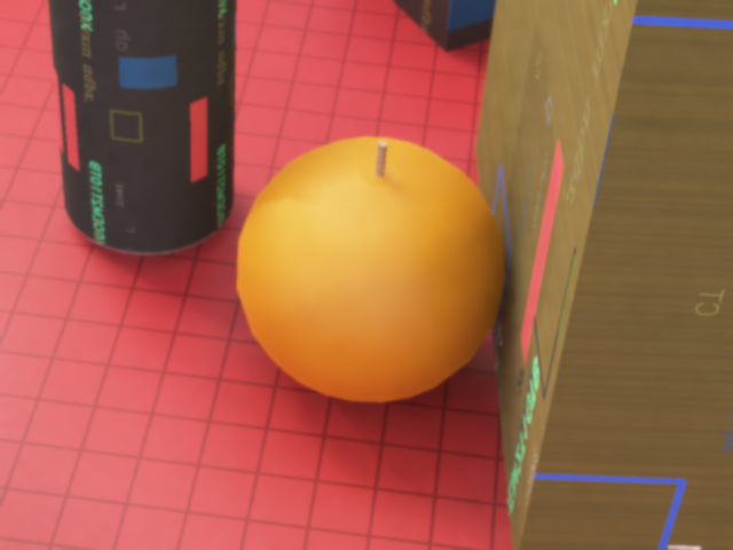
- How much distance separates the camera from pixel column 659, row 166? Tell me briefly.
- Roughly 32.3 centimeters.
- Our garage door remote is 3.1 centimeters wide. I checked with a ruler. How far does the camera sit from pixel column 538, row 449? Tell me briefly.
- Its depth is about 38.4 centimeters.
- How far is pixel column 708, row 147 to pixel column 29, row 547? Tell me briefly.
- Around 20.2 centimeters.
